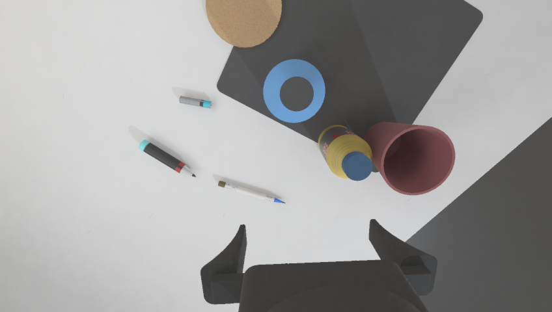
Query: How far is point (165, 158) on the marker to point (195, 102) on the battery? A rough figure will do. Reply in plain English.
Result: The 3D distance between point (165, 158) on the marker and point (195, 102) on the battery comes to 10 cm.
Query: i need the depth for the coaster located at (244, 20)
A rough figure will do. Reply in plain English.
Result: In camera coordinates, the coaster located at (244, 20) has a depth of 34 cm.
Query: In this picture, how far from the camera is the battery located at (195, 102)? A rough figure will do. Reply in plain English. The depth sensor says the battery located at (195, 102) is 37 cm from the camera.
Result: The depth at the battery located at (195, 102) is 37 cm.
